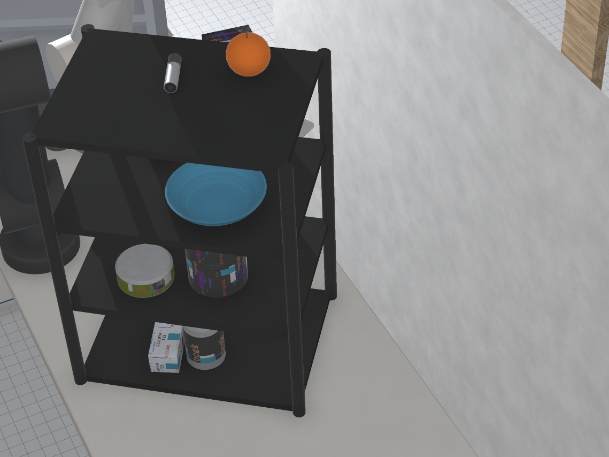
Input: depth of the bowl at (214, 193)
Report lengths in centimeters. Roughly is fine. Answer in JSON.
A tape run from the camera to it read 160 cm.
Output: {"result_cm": 160}
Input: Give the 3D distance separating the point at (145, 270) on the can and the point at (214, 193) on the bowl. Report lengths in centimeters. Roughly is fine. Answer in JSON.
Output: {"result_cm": 13}
